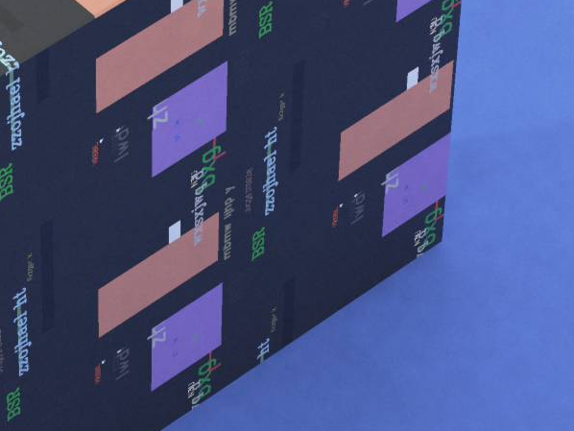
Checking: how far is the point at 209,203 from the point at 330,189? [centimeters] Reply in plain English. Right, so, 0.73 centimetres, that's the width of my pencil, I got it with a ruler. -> 6 centimetres or so.
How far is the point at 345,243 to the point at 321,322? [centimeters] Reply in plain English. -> Around 3 centimetres.
